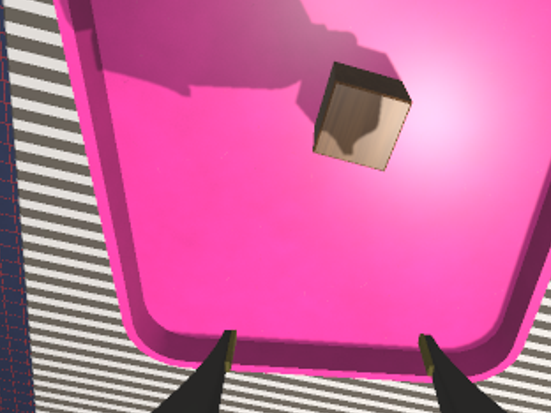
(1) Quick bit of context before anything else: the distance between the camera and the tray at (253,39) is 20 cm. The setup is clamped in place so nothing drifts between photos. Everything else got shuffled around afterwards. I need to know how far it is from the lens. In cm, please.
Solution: 20 cm
